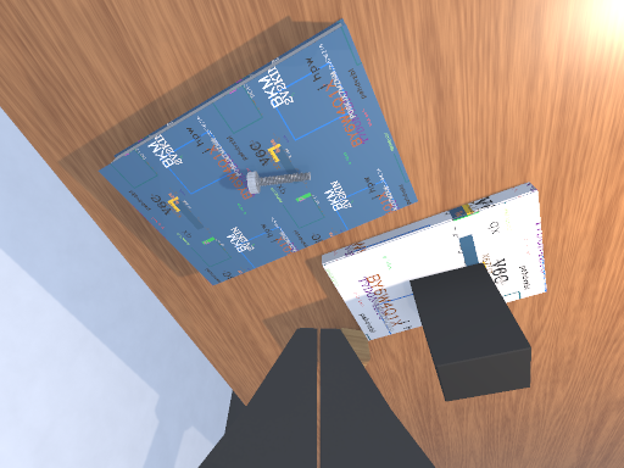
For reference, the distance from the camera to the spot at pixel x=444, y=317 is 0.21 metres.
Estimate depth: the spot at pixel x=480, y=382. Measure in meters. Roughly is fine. 0.2
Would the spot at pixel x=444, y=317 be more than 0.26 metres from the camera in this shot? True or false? False
